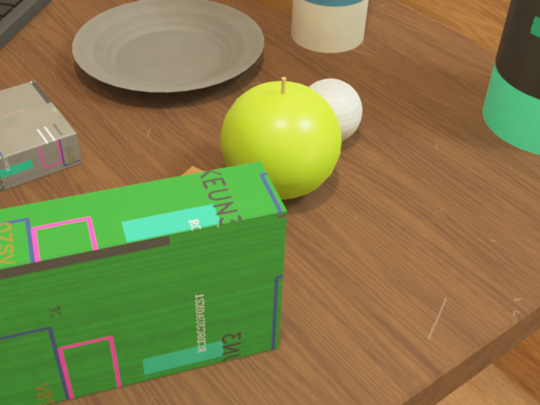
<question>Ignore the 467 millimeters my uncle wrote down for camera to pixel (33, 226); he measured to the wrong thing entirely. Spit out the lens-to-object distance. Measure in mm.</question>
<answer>About 300 millimeters</answer>
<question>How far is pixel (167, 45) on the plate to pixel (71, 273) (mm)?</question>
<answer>About 336 millimeters</answer>
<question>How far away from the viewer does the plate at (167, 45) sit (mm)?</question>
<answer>About 594 millimeters</answer>
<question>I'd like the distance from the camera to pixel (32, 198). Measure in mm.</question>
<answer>About 455 millimeters</answer>
